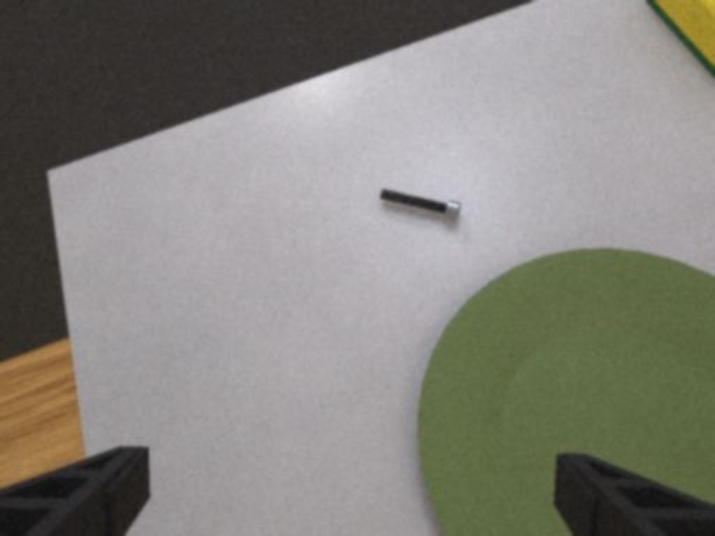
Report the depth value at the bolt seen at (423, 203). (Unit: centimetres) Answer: 37.9 centimetres
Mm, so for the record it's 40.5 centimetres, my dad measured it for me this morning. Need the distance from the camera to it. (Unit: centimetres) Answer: 40.5 centimetres
